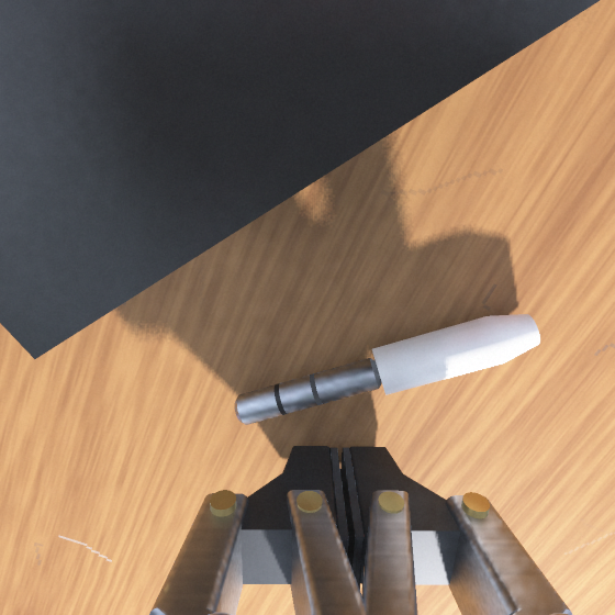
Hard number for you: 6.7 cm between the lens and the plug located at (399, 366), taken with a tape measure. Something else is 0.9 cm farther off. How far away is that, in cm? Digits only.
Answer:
7.6
